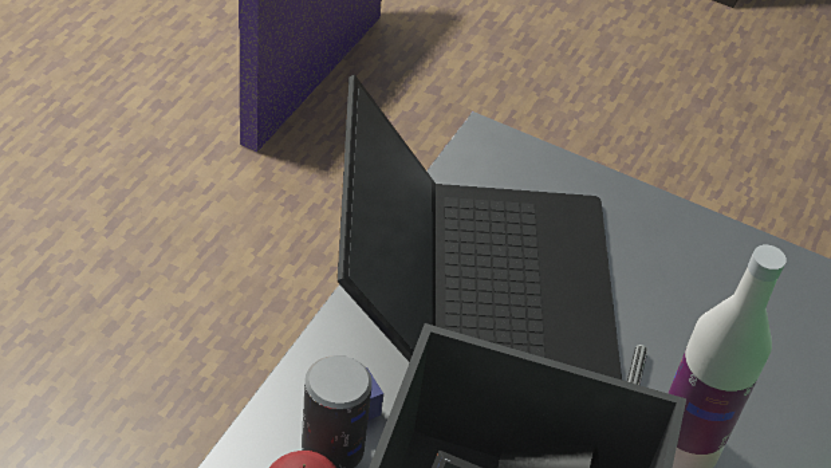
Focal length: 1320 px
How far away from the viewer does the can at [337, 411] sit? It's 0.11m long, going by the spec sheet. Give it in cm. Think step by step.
Actual span ≈ 11.0 cm (as stated)
Endpoints: (329, 460), (341, 355)
Apparent span = sqrt((341 - 329)^2 + (460 - 355)^2) = 106 px
Distance from the camera = focal length * actual span / apparent span = 1320 * 11.0 / 106 = 137.0 cm
